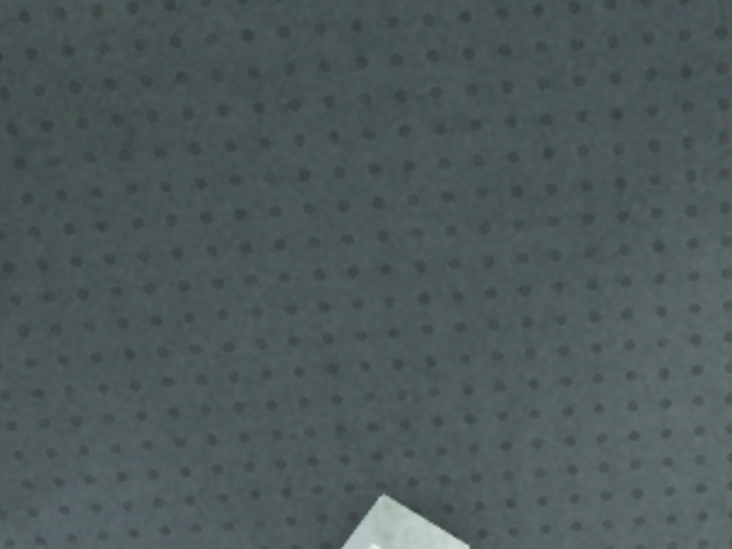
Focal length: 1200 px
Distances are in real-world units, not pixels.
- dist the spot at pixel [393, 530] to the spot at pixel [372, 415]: 3 centimeters
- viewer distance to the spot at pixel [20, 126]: 31 centimeters
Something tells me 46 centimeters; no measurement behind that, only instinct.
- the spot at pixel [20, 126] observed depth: 31 centimeters
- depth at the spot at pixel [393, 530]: 31 centimeters
